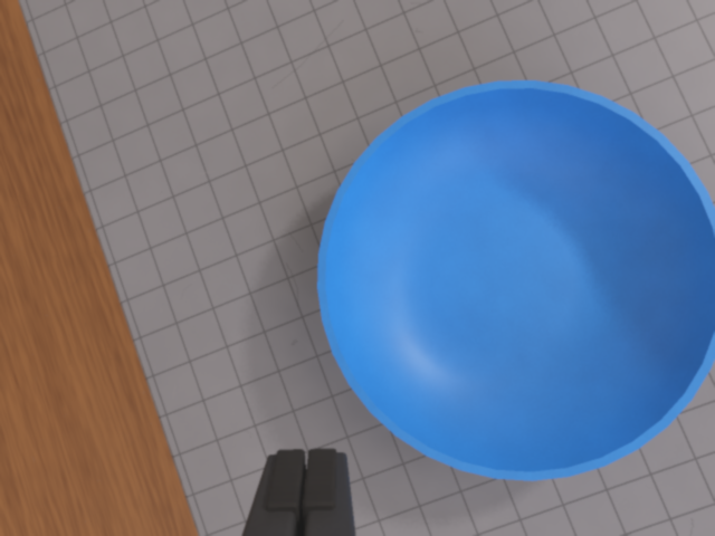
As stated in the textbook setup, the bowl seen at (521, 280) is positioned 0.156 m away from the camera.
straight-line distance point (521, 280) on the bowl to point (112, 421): 0.747 m
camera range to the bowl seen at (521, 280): 0.156 m
